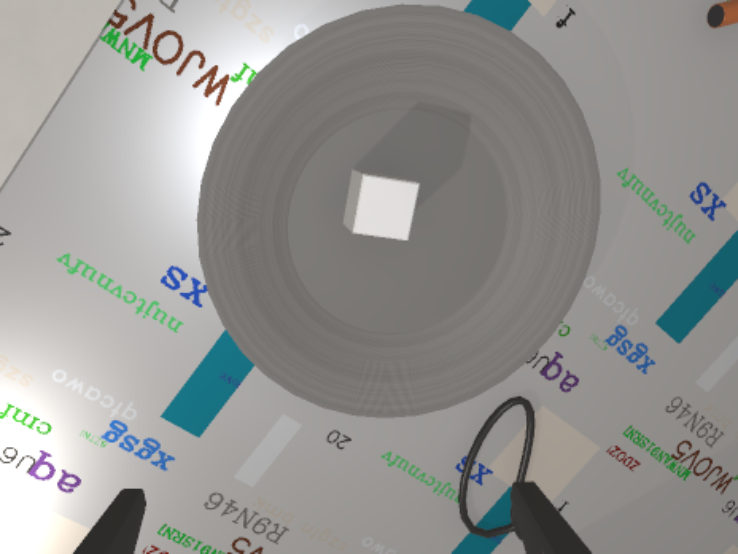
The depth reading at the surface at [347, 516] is 41.2 cm.
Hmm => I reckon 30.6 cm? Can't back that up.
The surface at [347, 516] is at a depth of 41.2 cm.
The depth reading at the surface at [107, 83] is 29.7 cm.
